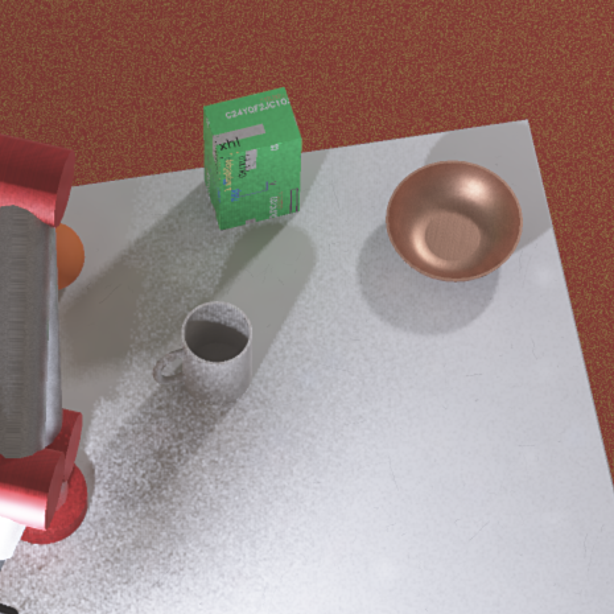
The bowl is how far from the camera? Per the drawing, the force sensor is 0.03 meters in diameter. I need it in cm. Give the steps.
Actual span ~ 14.6 cm
Endpoints: (408, 174), (500, 266)
Span in the image = sqrt((500 - 408)**2 + (266 - 174)**2) = 130 px
Focal length ~ 3840 px
Distance = focal length * actual span / span in the image = 3840 * 14.6 / 130 = 431.3 cm
